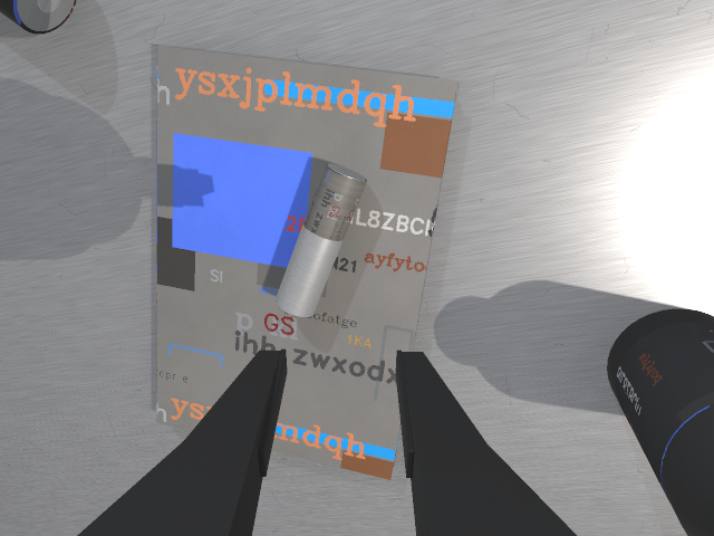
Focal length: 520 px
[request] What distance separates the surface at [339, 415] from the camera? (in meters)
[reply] Its depth is about 0.26 meters.
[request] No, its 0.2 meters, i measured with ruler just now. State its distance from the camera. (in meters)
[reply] The answer is 0.2 meters.
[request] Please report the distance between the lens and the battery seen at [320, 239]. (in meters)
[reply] The depth is 0.17 meters.
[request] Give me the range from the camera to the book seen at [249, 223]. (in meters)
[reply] 0.19 meters.
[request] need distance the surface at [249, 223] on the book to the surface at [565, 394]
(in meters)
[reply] Straight line: 0.13 meters.
